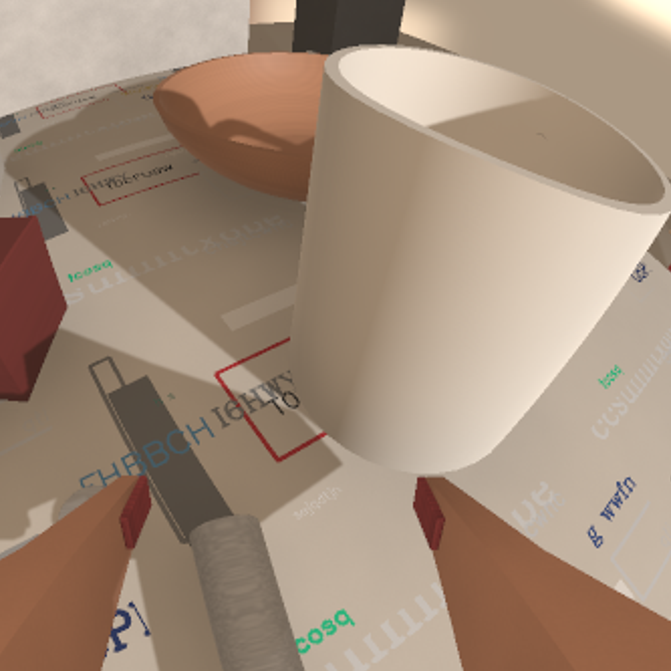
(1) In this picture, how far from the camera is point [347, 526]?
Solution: About 122 millimetres from the camera.
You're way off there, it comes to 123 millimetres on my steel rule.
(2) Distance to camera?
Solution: That's 123 millimetres.
